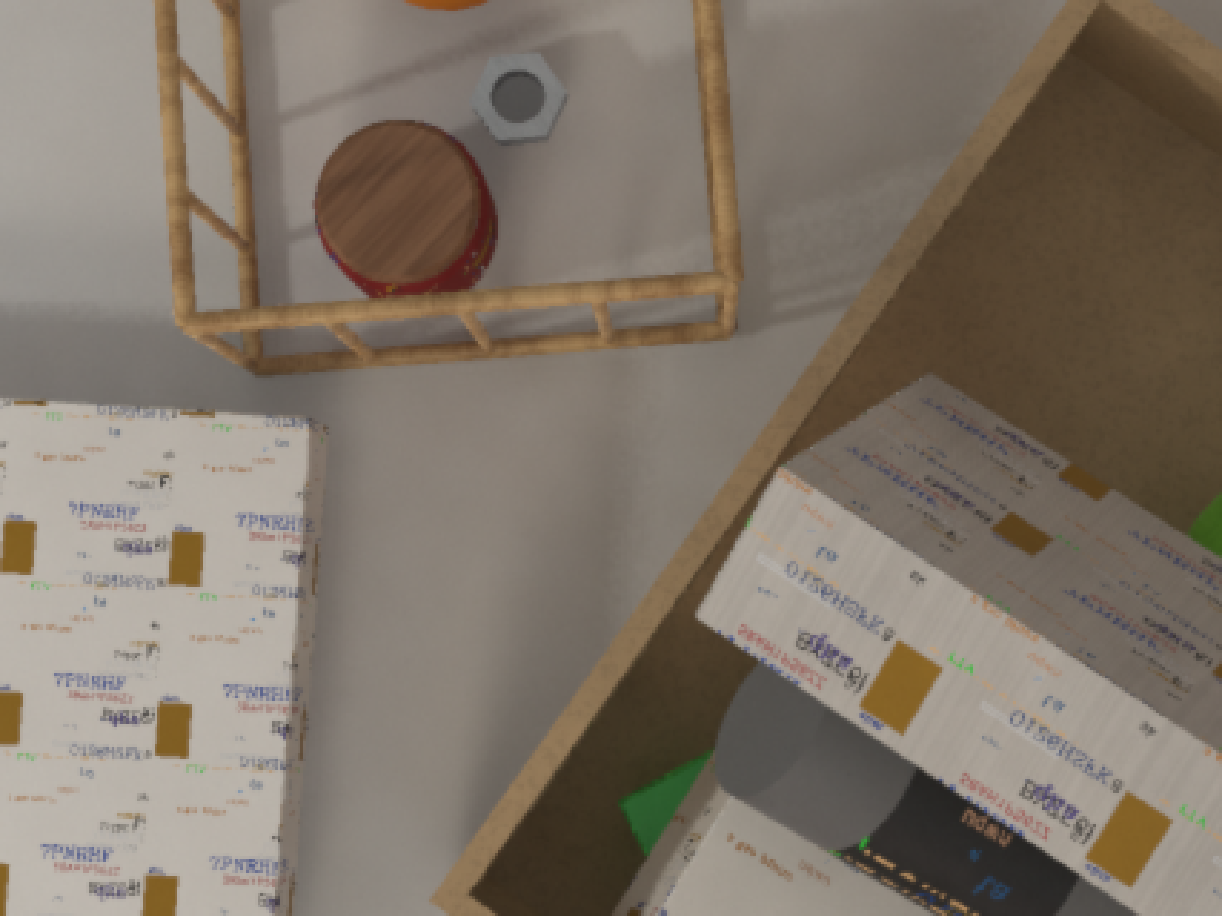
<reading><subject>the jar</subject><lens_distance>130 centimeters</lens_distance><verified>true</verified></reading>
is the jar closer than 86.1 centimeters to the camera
no
